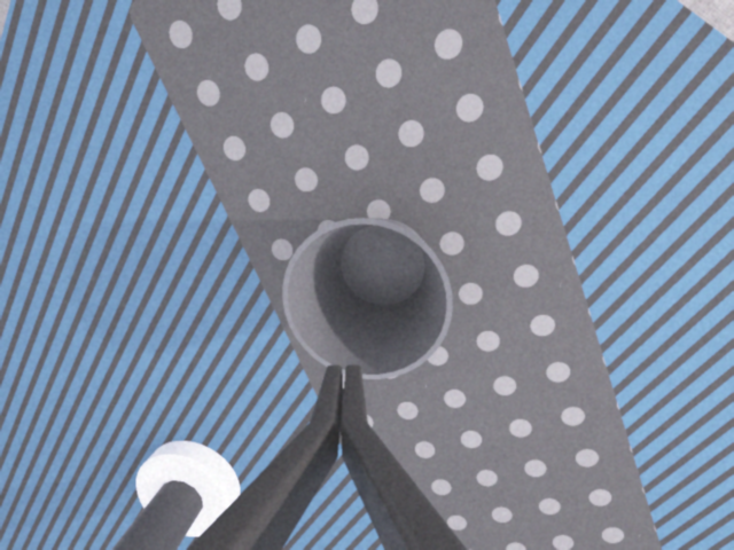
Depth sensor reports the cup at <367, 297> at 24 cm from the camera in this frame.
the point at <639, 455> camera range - 24.6 cm.
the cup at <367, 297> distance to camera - 24 cm.
